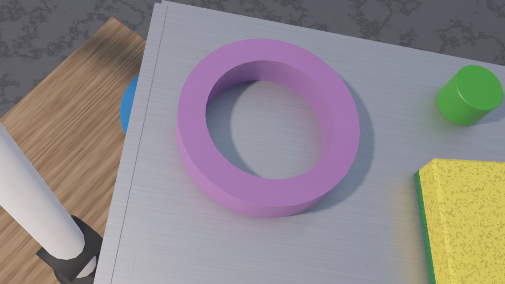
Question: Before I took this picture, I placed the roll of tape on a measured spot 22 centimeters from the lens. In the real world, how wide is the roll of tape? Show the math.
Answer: Depth = 22.0 cm (your figure)
Endpoints: (176, 119), (359, 138)
Span in pixels = √((359 − 176)² + (138 − 119)²) = 184 px
Focal length ≈ 520 px
True span = depth × span in pixels ÷ focal length = 22.0 × 184 ÷ 520 = 7.8 cm
